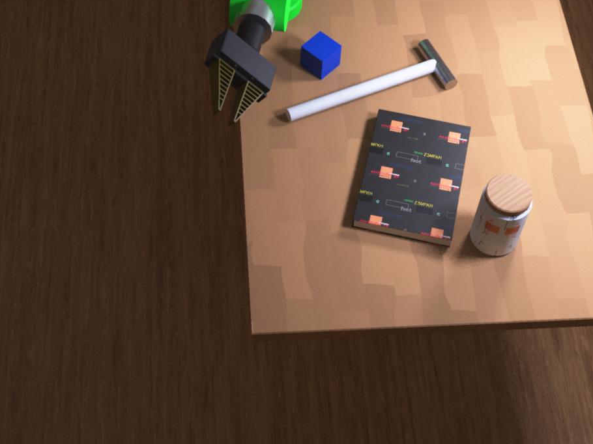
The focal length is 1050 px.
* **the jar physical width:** 0.08 m.
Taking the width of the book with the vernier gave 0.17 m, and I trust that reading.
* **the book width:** 0.17 m.
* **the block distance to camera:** 1.97 m.
